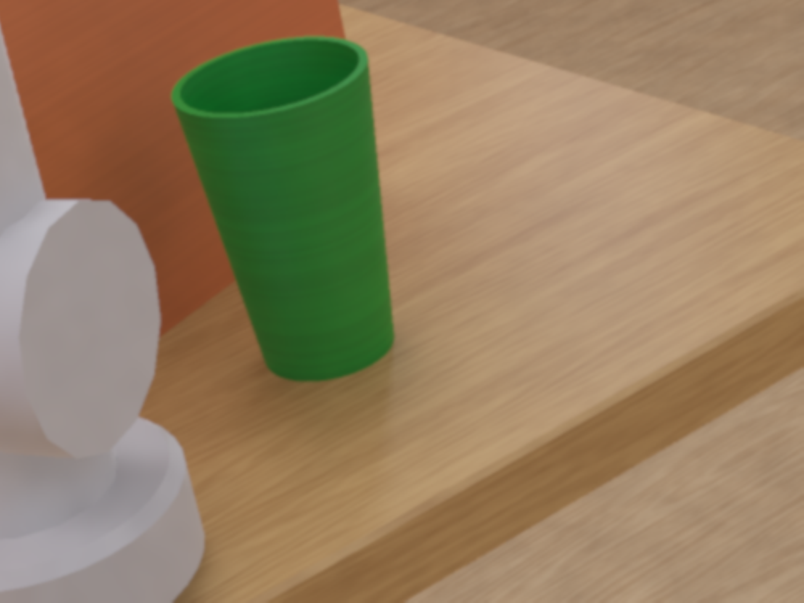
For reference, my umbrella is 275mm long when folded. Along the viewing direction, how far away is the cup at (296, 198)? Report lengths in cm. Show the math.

Physical span ≈ 5.7 cm
Edge pixels: (215, 218), (381, 202)
Span in pixels = sqrt((381 - 215)^2 + (218 - 202)^2) = 167 px
Focal length ≈ 2060 px
Depth = focal length * physical span / span in pixels = 2060 * 5.7 / 167 = 70.3 cm
